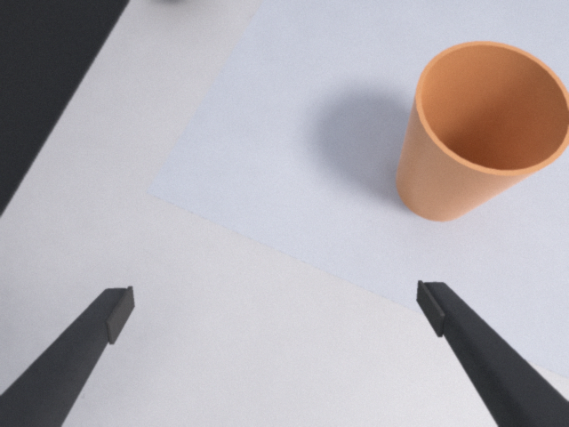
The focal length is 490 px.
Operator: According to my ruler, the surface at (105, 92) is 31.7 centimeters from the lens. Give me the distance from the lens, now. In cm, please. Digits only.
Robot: 31.7
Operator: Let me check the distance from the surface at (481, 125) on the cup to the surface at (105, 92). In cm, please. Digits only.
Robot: 23.4
